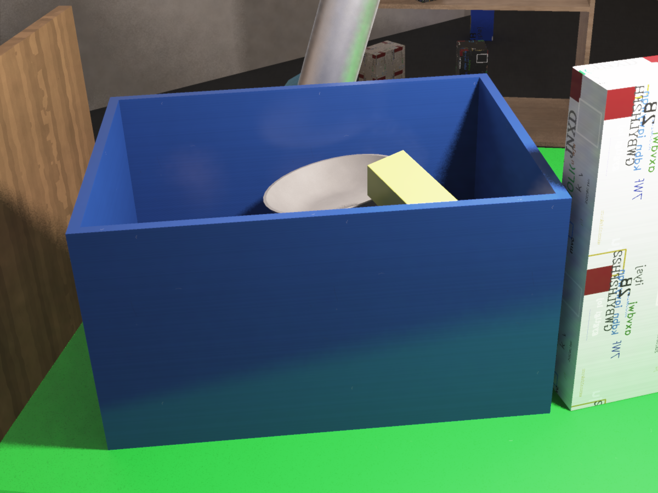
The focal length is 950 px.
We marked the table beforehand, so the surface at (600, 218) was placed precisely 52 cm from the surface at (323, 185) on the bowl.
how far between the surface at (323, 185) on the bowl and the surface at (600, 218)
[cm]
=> 52
